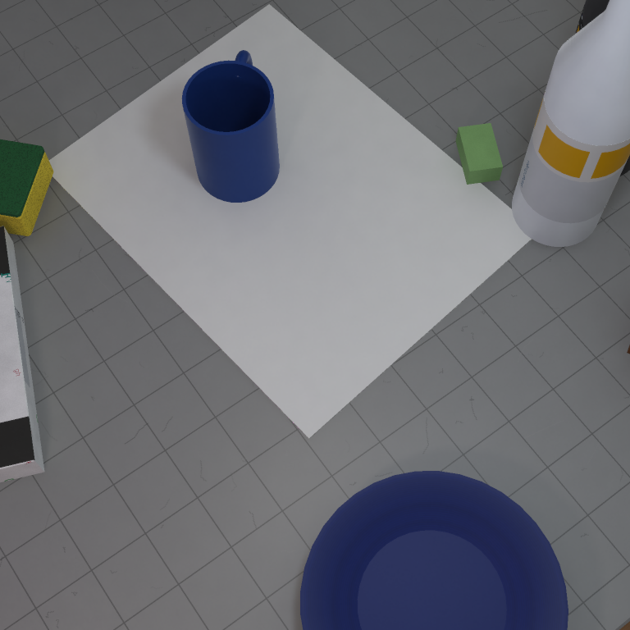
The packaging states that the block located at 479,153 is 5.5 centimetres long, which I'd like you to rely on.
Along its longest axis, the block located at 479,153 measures 5.5 centimetres.
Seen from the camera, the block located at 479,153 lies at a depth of 94.6 centimetres.
